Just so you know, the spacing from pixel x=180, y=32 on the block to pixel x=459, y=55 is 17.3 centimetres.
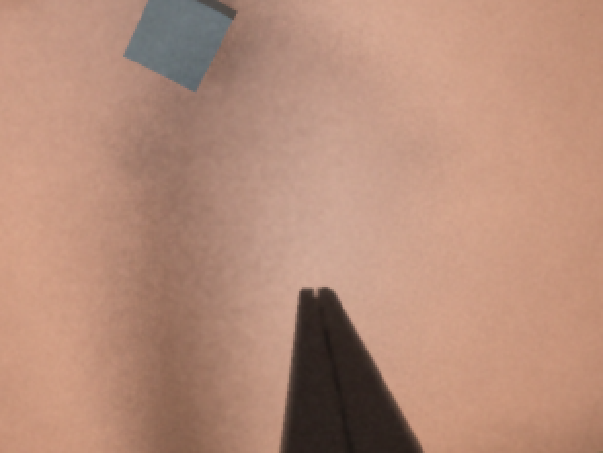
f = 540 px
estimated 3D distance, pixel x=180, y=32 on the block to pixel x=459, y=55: 17.3 centimetres
